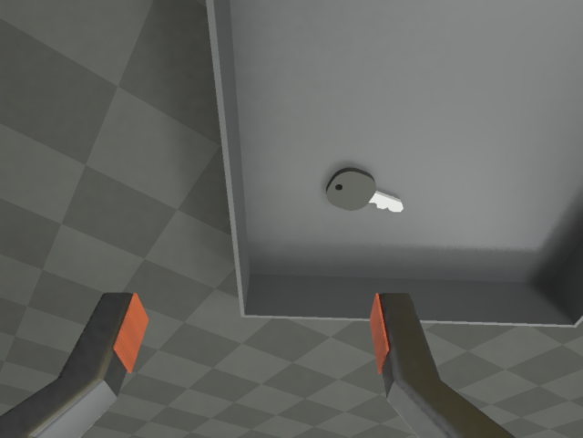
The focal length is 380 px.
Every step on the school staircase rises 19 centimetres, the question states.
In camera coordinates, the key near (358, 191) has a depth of 20 centimetres.
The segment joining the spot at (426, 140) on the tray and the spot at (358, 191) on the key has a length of 4 centimetres.
